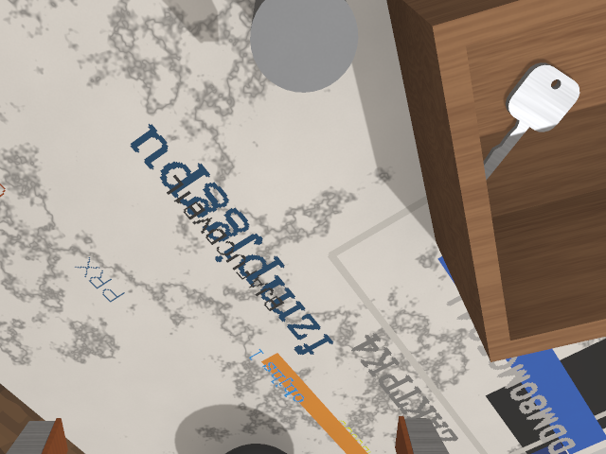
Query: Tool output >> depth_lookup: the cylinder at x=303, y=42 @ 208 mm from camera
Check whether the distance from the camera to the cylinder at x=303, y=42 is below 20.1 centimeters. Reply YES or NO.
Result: NO.
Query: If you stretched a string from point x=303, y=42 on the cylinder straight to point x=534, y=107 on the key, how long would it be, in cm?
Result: 12.4 centimeters.
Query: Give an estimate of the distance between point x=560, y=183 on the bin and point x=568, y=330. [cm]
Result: 9.4 centimeters.
